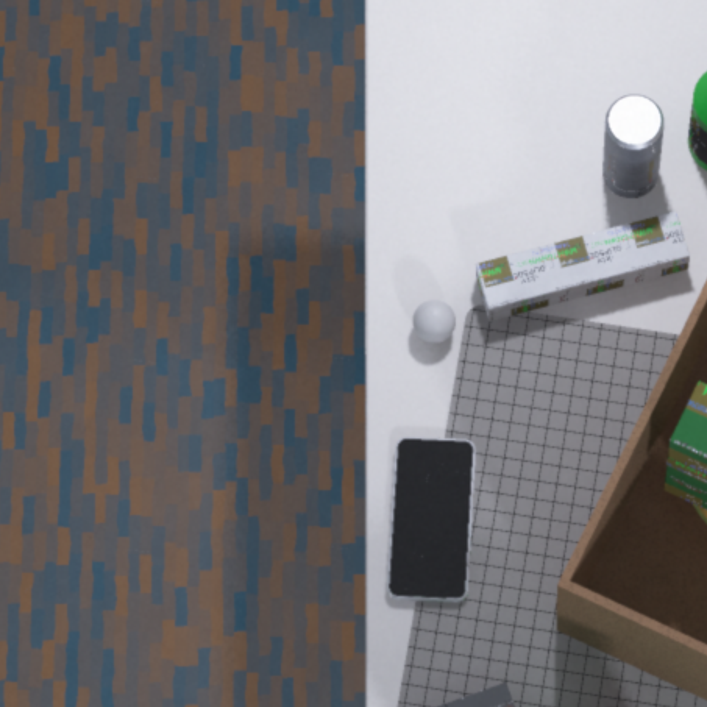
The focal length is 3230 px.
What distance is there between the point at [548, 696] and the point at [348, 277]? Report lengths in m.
0.97 m
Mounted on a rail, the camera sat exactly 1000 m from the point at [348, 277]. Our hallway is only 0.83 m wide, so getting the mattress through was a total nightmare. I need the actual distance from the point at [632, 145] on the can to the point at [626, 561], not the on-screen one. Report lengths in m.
0.37 m
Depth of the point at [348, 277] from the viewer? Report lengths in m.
Roughly 3.74 m. The 1000 m figure must have the wrong number or unit.
